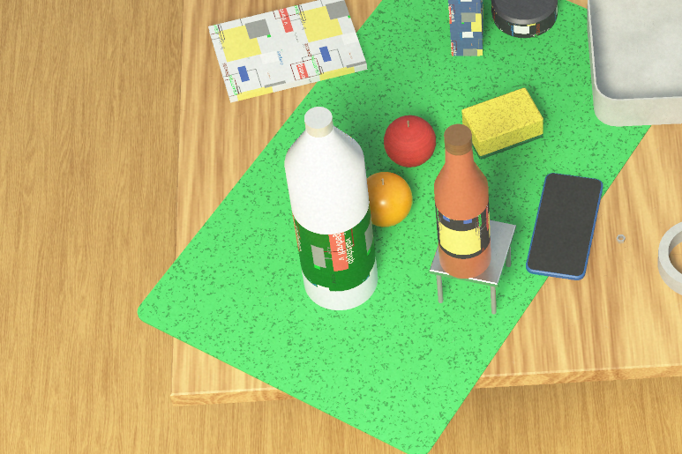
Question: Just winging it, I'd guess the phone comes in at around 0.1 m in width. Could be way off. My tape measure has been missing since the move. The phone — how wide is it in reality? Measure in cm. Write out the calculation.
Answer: Depth ≈ 273.9 cm
Edges: (535, 220), (593, 232)
Span in the image = √((593 − 535)² + (232 − 220)²) = 59 px
Focal length ≈ 2280 px
Physical span = depth × span in the image ÷ focal length = 273.9 × 59 ÷ 2280 = 7.1 cm
